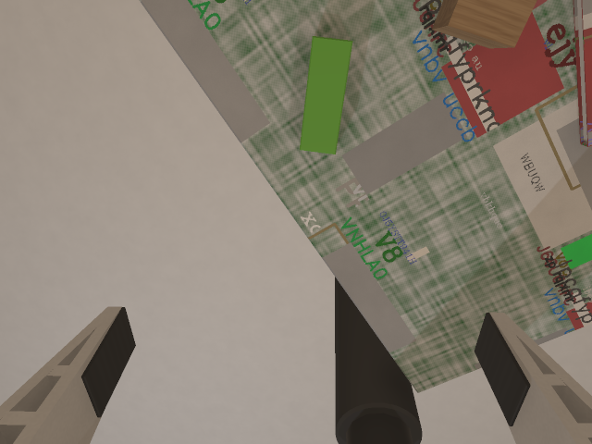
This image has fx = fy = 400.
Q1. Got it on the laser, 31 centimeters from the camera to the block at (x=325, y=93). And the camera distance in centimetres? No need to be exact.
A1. According to the information above, 31 centimeters.

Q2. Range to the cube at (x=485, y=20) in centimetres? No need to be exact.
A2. That's 26 centimeters.

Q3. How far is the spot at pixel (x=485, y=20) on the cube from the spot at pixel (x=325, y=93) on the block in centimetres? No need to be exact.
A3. Straight line: 12 centimeters.

